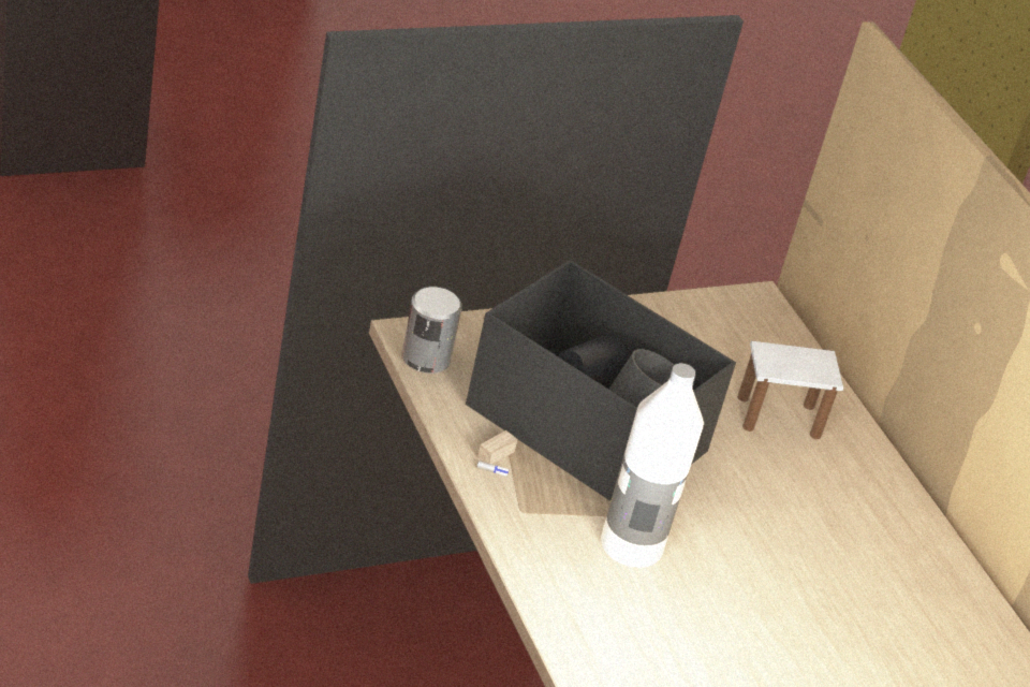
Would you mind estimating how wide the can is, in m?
0.07 meters
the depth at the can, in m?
3.02 meters
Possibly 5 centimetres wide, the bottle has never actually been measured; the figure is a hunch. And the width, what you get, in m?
0.09 meters
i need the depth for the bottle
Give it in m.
2.73 meters
